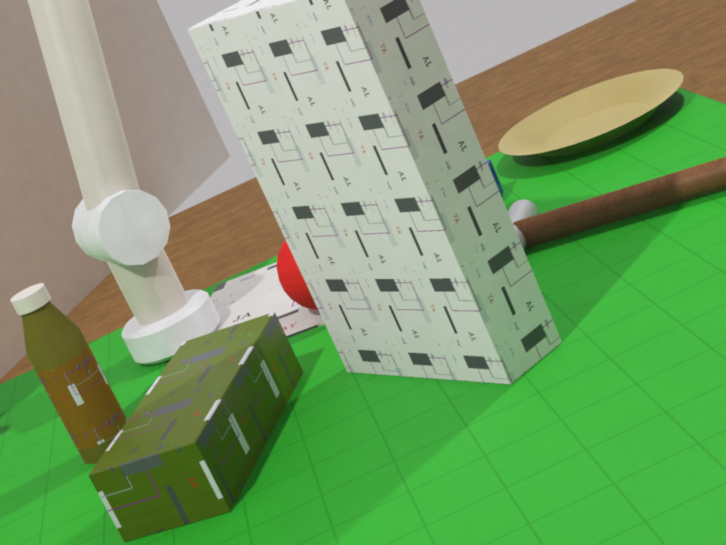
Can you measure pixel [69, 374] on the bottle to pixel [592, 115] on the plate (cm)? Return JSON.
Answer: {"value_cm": 65.3}
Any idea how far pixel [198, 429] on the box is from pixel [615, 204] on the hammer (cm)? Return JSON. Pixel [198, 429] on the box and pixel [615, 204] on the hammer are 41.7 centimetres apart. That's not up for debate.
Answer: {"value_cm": 41.7}
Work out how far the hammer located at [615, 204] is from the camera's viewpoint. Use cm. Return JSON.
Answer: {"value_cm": 125.3}
